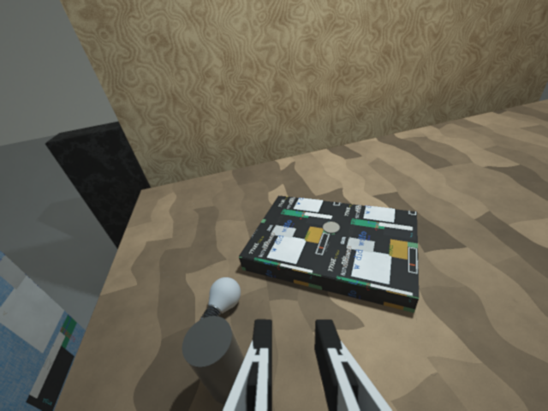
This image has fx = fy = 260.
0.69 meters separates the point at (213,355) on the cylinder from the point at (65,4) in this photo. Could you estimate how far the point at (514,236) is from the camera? approx. 0.37 meters
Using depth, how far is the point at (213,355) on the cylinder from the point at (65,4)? 0.69 meters
